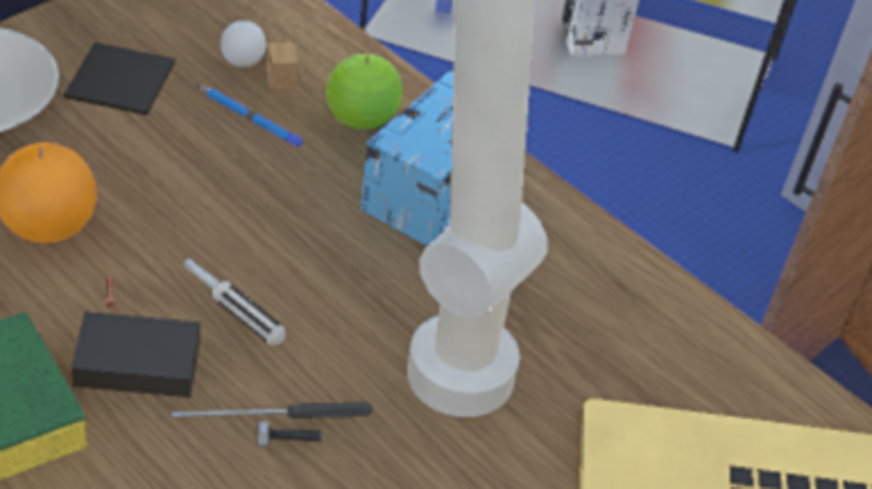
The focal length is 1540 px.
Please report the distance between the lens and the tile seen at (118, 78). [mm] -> 1347 mm
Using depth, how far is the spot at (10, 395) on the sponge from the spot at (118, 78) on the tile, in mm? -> 392 mm
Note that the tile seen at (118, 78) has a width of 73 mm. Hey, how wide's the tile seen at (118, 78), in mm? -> 73 mm
